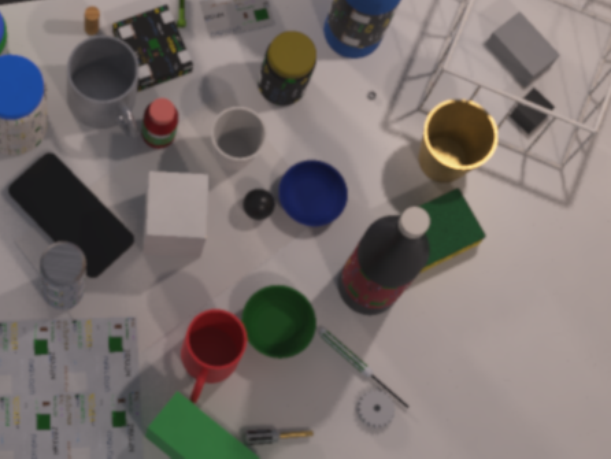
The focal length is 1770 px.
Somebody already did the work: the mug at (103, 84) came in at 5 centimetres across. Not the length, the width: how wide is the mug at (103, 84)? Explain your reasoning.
Actual size: about 5.0 cm (as stated)
There's nothing to calculate: the width is 5.0 cm.
